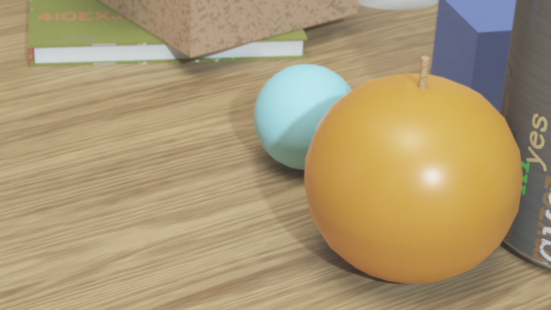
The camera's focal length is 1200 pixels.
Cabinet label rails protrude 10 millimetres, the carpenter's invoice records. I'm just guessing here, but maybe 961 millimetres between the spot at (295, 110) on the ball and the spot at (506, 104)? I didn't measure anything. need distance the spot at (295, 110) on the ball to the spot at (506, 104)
It's about 78 millimetres.
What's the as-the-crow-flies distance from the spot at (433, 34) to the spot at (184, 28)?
I get 133 millimetres.
